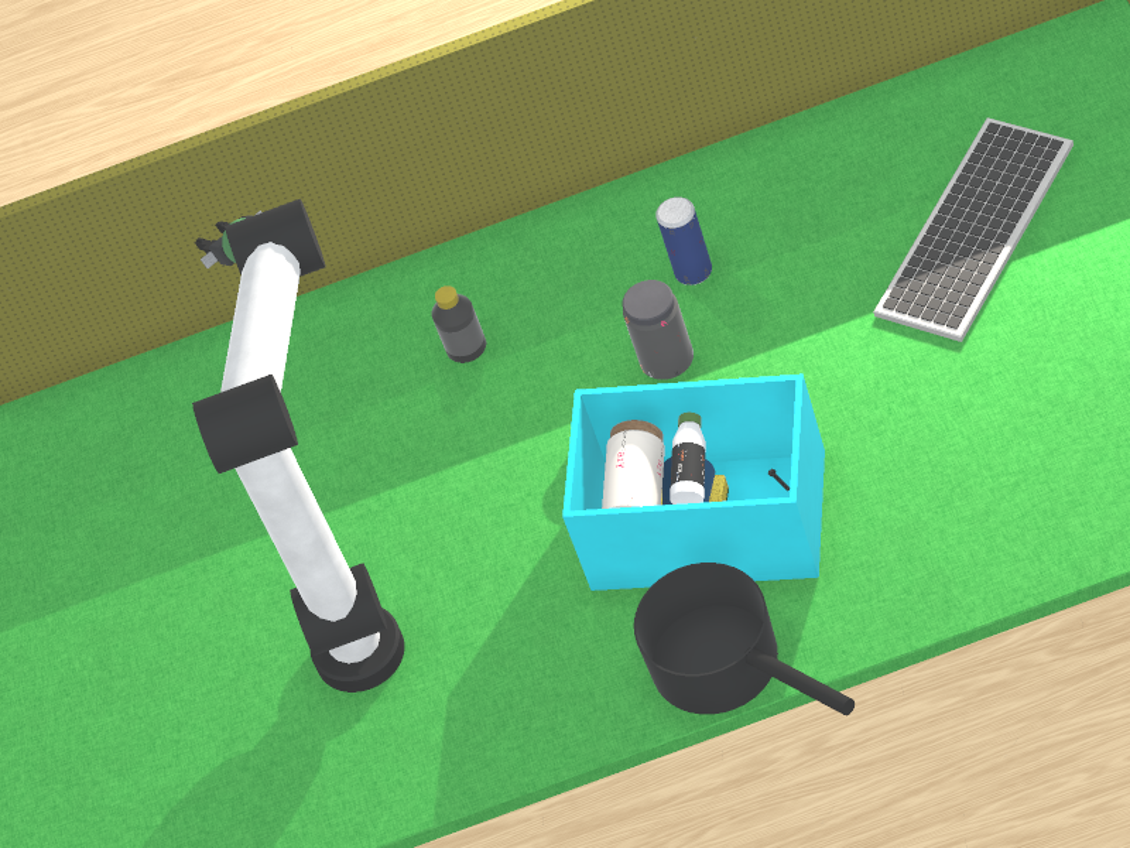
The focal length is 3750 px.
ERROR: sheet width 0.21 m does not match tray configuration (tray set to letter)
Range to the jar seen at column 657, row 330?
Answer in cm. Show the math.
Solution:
True size ≈ 7.1 cm
Endpoints: (632, 338), (682, 321)
Size in the image = √((682 − 632)² + (338 − 321)²) = 53 px
Distance = focal length × true size / size in the image = 3750 × 7.1 / 53 = 502.4 cm
